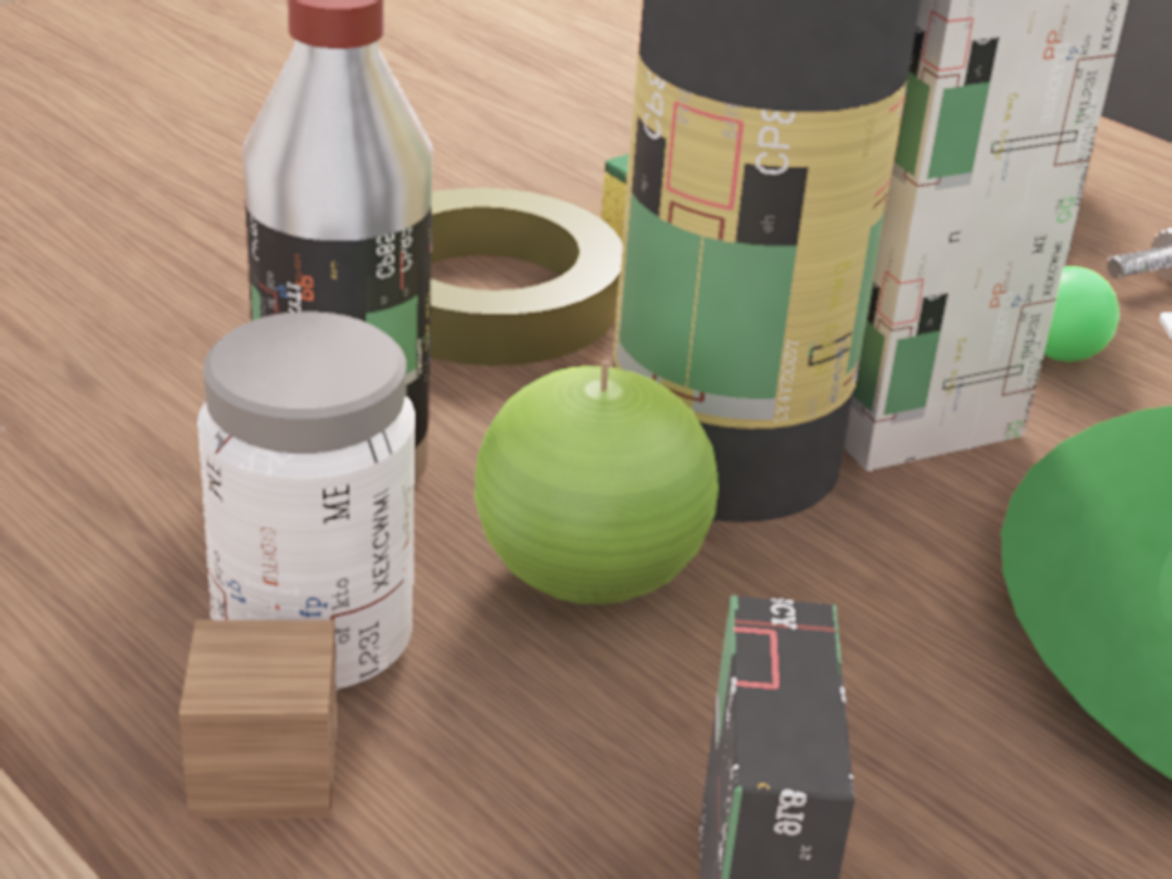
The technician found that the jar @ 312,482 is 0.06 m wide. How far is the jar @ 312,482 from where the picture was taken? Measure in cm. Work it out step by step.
Real size = 6.0 cm (given)
Edge pixels: (204, 500), (412, 500)
Size in the image = 412 - 204 = 208 px
Focal length ≈ 1760 px
Depth = focal length × real size / size in the image = 1760 × 6.0 / 208 = 50.8 cm
